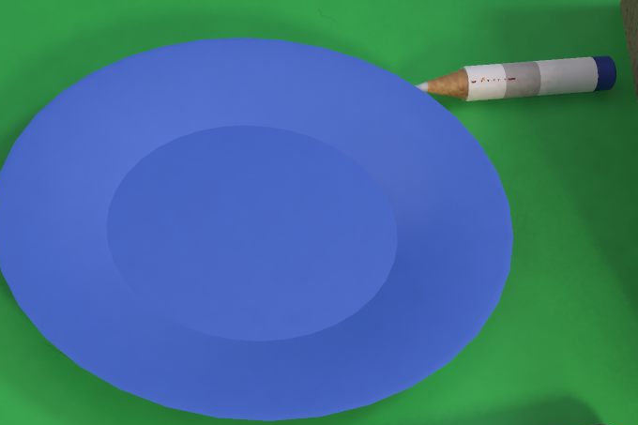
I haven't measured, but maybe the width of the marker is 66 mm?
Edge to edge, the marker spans 16 mm.
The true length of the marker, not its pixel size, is 95 mm.
